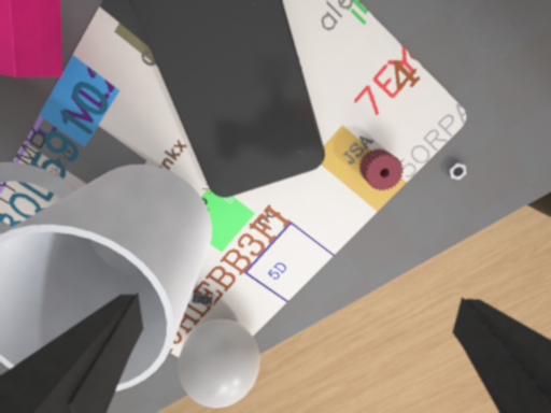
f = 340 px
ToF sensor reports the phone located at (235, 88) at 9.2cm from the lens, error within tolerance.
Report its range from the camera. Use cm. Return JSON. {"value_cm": 9.2}
